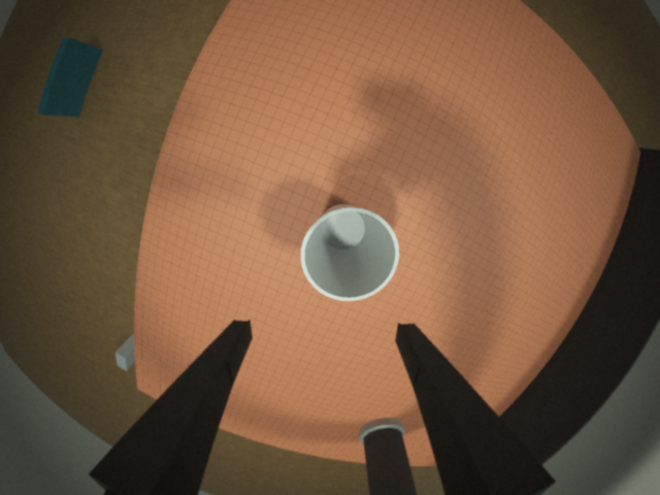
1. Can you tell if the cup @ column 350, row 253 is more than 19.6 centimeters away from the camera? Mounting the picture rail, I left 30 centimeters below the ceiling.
Yes.
